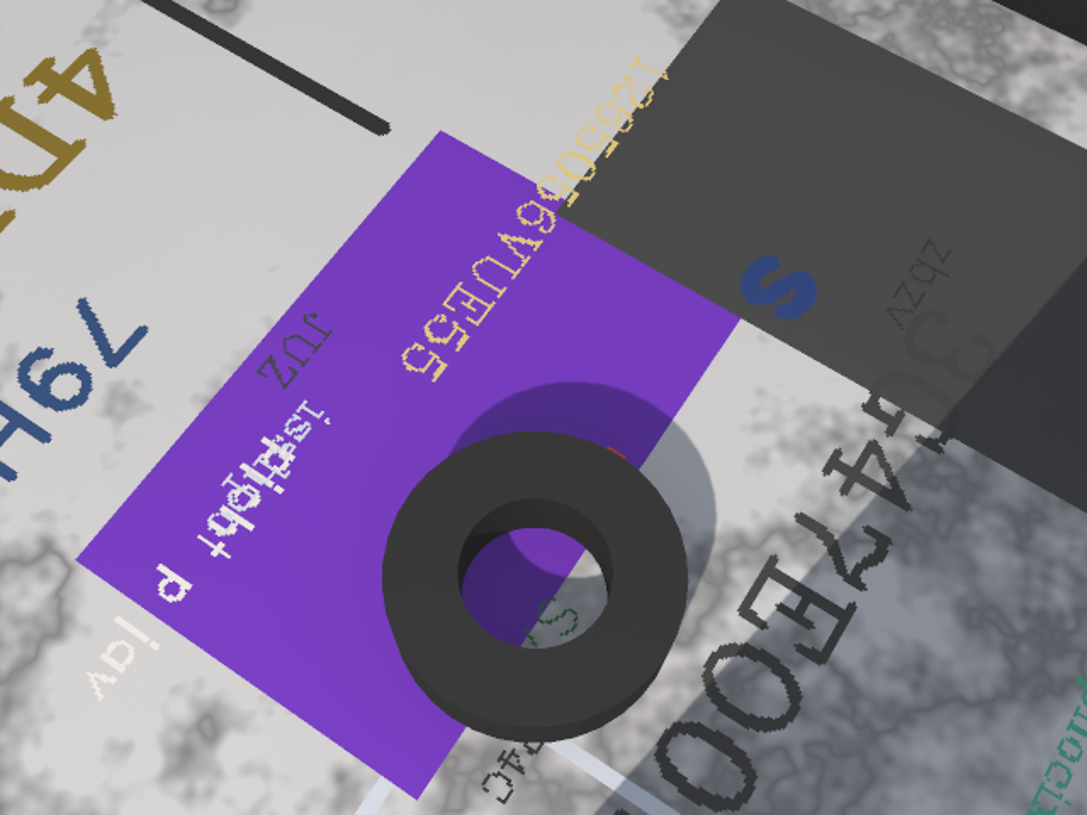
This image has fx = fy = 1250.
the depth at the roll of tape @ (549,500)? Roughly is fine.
26 cm

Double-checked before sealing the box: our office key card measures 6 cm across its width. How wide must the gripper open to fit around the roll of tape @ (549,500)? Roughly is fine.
6 cm

